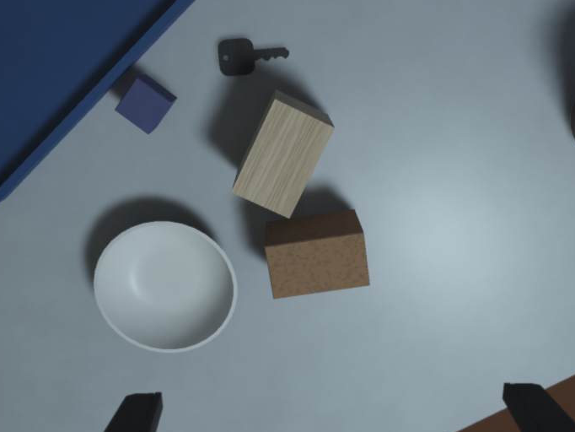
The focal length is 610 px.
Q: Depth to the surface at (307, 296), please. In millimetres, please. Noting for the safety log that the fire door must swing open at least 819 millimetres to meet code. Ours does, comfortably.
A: Approximately 510 millimetres.
